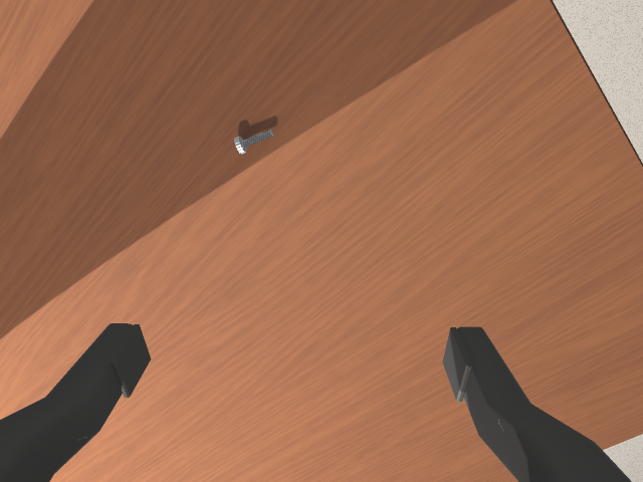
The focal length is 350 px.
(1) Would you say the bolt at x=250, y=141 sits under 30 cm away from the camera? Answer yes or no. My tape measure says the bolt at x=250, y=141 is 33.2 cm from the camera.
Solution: No.
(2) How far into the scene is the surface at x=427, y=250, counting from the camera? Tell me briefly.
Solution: The camera is 39.7 cm from the surface at x=427, y=250.
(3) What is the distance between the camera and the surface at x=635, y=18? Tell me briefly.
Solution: That's 135.8 cm.
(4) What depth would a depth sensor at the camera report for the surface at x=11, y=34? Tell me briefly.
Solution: It's 30.4 cm away.
